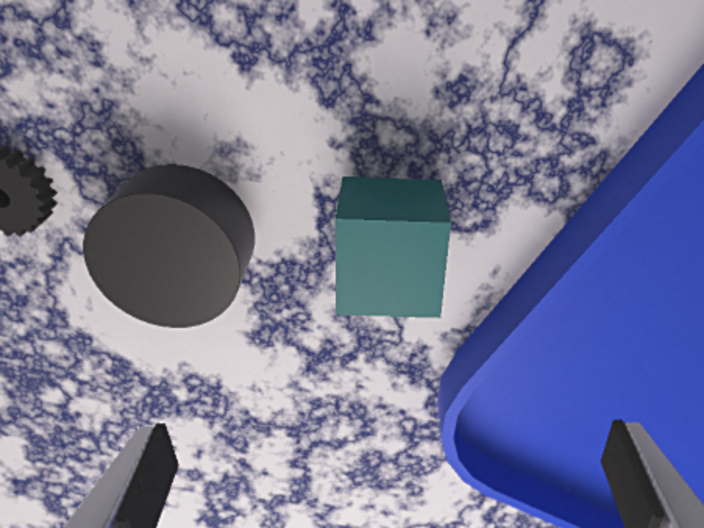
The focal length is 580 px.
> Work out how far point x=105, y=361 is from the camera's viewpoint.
about 0.279 meters
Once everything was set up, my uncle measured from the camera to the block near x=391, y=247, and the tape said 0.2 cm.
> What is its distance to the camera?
I think there's been a mix-up: it looks like 0.198 meters, not 0.2 cm.
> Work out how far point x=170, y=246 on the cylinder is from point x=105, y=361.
about 0.099 meters
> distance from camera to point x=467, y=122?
about 0.214 meters
